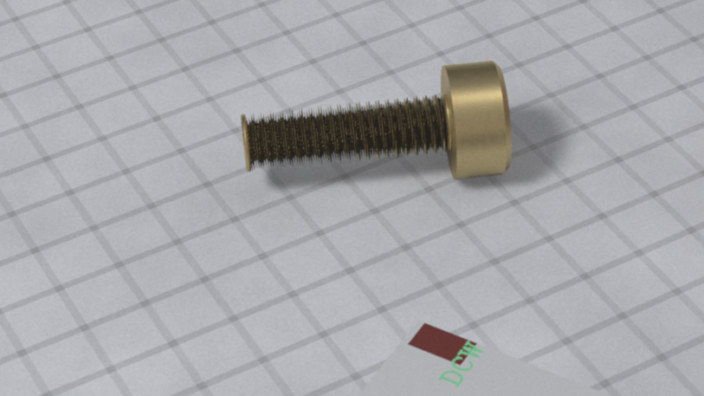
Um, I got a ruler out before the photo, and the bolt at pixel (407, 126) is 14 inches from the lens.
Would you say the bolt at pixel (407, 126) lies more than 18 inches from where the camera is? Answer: no
